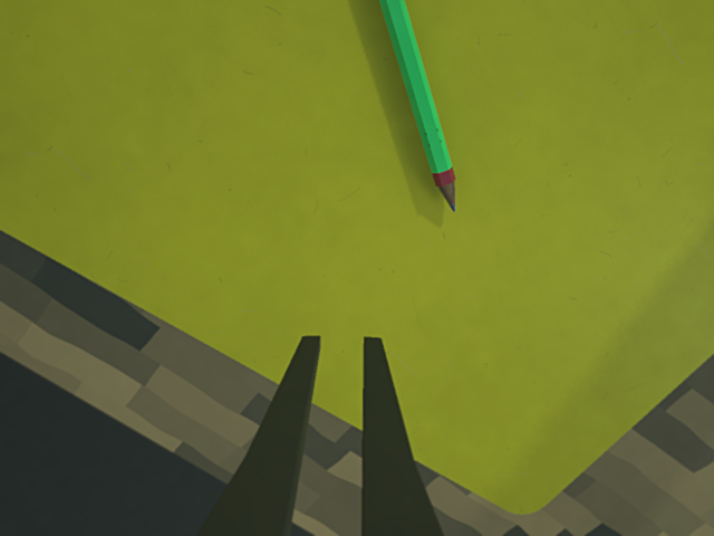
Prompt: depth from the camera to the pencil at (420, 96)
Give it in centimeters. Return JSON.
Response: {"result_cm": 17.3}

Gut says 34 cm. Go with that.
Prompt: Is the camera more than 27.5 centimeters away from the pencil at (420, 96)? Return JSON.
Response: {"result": false}

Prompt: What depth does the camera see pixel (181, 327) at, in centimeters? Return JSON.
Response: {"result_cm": 21.7}

